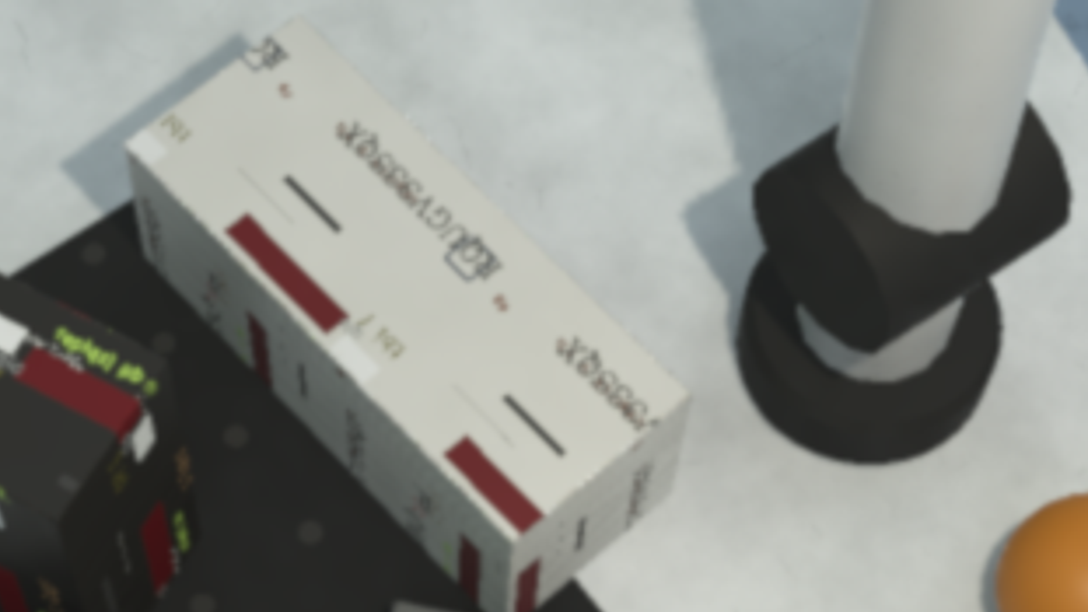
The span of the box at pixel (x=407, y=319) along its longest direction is 22.5 centimeters.
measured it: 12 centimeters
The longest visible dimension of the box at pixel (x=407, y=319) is 12 centimeters.
